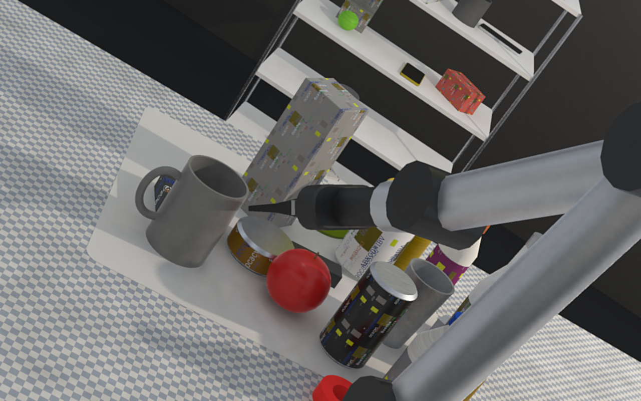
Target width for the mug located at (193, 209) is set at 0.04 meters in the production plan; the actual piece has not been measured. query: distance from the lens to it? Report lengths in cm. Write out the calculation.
Actual size ≈ 11.2 cm
Endpoints: (143, 177), (225, 230)
Apparent size = √((225 − 143)² + (230 − 177)²) = 98 px
Focal length ≈ 1070 px
Depth = focal length × actual size ÷ apparent size = 1070 × 11.2 ÷ 98 = 122.3 cm
